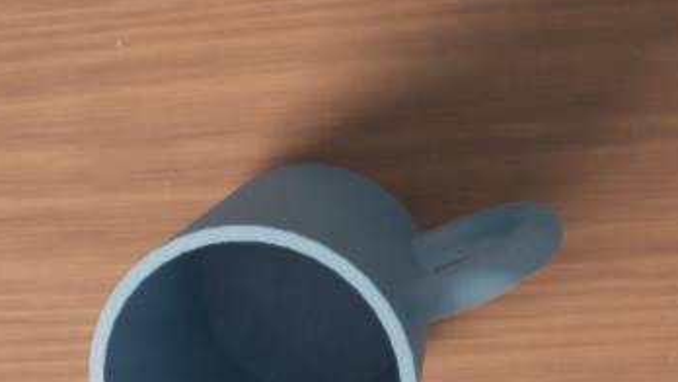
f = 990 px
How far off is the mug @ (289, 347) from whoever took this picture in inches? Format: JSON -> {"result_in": 11}
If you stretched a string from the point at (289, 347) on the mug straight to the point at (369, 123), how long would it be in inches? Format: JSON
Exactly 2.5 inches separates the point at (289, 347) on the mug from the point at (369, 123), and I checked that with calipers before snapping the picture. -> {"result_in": 2.5}
